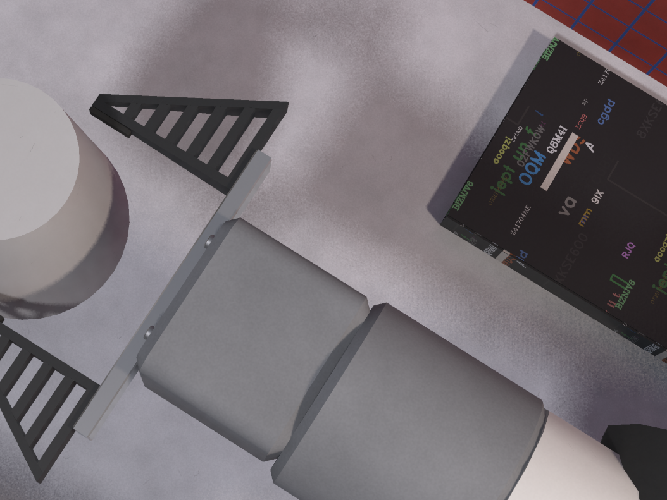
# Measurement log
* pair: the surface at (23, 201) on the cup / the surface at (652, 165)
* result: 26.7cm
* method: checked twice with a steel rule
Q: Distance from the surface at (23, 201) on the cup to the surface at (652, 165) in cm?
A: 26.7
